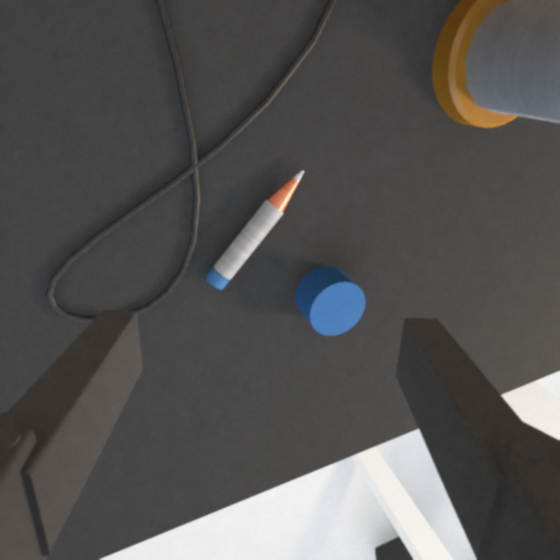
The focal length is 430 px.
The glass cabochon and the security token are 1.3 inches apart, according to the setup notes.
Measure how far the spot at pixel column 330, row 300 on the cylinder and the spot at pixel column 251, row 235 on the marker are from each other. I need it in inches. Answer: 3
